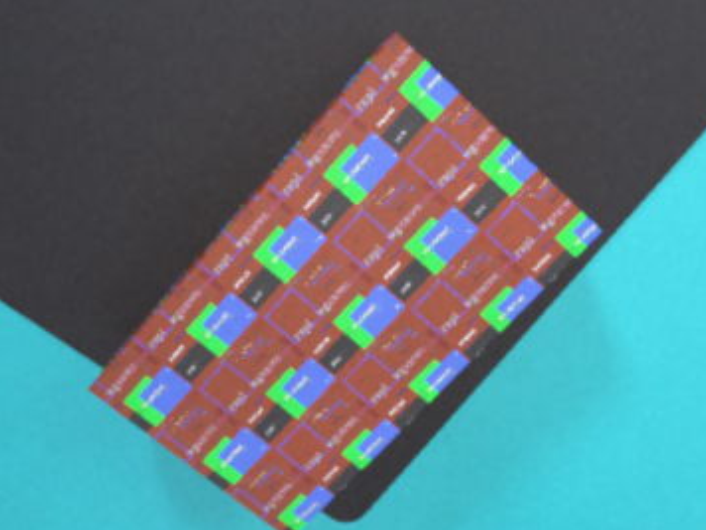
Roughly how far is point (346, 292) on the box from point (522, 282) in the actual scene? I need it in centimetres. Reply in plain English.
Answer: Going straight from point (346, 292) on the box to point (522, 282) covers 8.4 cm.
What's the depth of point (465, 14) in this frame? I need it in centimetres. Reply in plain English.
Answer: The z-distance from the camera to point (465, 14) is 37.5 cm.
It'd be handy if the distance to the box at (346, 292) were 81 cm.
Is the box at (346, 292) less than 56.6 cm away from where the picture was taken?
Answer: Yes
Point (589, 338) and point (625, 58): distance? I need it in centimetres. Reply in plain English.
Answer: Point (589, 338) and point (625, 58) are 15.7 cm apart.
